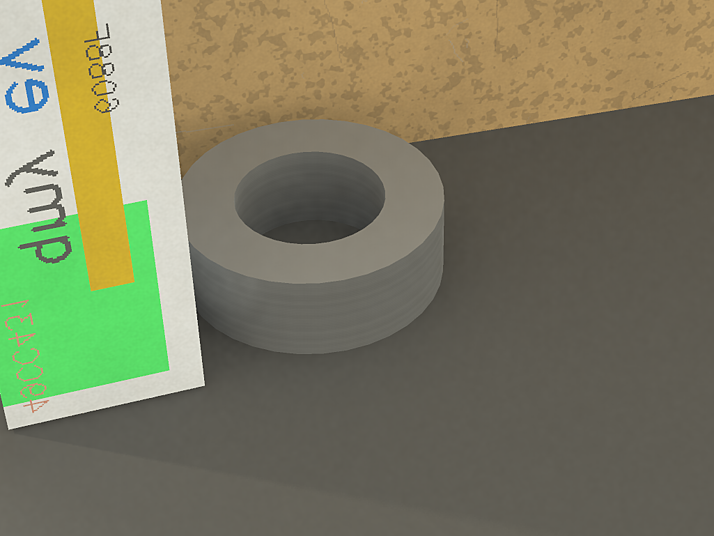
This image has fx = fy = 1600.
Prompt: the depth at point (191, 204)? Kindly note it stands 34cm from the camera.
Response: 34cm

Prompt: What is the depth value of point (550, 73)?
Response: approx. 38.6cm

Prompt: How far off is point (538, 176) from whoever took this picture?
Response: approx. 37.7cm

